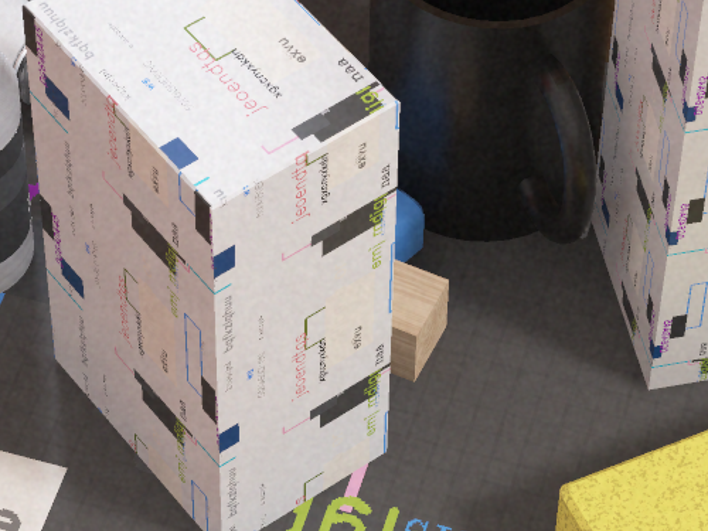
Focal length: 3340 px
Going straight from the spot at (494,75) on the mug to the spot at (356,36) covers 128 mm.
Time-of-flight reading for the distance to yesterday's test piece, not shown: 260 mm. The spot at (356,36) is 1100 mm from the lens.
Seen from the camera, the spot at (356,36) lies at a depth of 1100 mm.
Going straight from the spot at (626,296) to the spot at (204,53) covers 198 mm.
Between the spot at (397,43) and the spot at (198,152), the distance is 150 mm.
